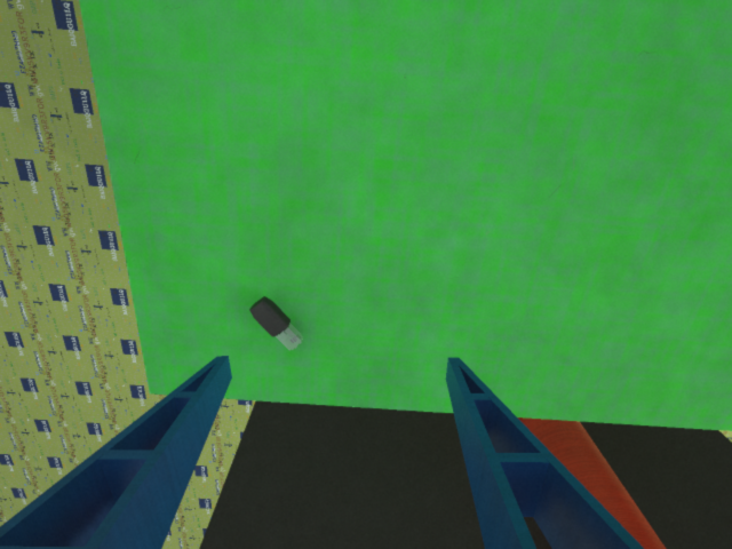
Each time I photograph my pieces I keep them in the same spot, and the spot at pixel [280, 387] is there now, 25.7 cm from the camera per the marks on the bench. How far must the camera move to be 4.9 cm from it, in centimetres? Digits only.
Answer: 20.8
